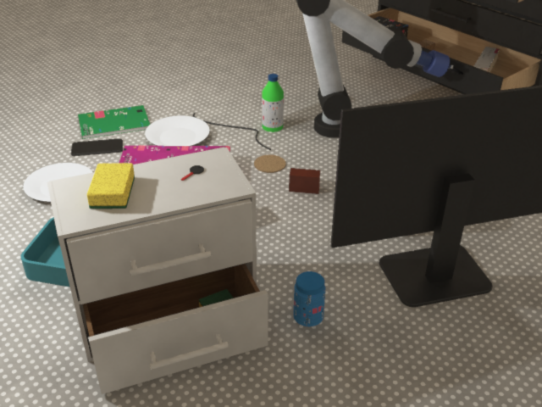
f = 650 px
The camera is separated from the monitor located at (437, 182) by 132.6 centimeters.
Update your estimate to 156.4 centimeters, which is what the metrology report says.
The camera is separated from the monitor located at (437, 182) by 156.4 centimeters.
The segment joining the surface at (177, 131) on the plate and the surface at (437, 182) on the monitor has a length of 112 centimeters.
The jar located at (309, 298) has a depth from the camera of 154.4 centimeters.
